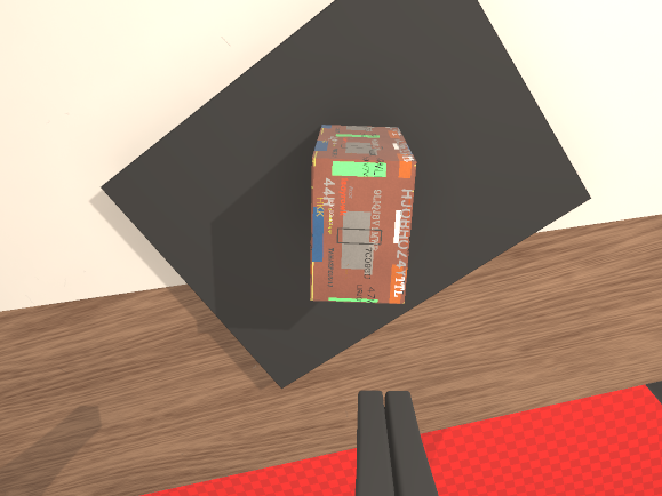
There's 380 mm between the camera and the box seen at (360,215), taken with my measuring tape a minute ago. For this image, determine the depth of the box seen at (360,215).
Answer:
380 mm
